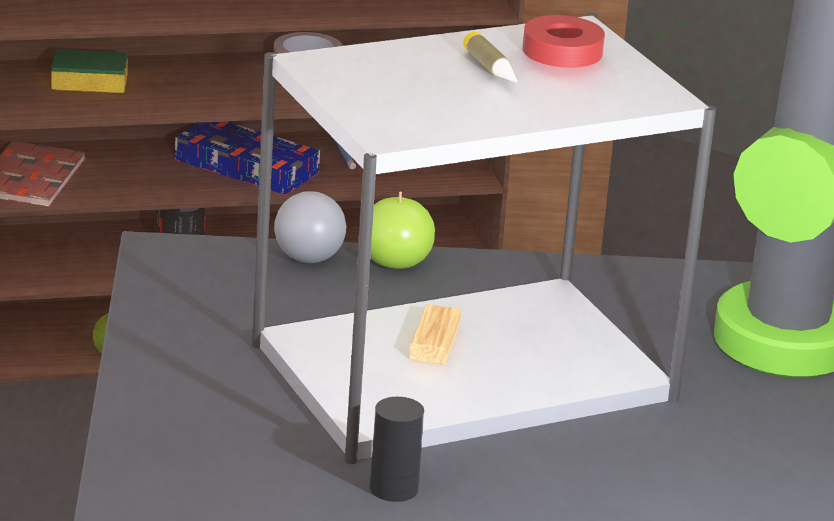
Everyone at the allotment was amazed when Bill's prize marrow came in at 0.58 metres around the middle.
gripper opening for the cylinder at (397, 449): 0.04 metres
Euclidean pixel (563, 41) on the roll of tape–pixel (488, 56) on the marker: 0.07 metres
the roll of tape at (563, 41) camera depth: 2.29 metres
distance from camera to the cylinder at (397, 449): 2.17 metres
